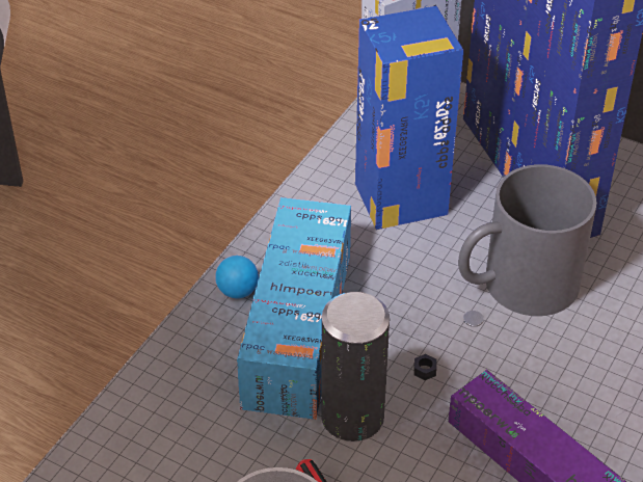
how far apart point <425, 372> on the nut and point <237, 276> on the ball Close to 19 centimetres.
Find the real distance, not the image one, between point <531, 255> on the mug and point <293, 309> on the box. Approximately 21.3 centimetres.
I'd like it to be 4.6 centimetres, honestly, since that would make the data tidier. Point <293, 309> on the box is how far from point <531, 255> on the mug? They're about 21.3 centimetres apart.
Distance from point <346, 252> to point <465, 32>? Close to 51 centimetres.
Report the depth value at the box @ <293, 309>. 115.7 centimetres or so.
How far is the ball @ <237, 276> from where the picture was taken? Looks like 122.9 centimetres.
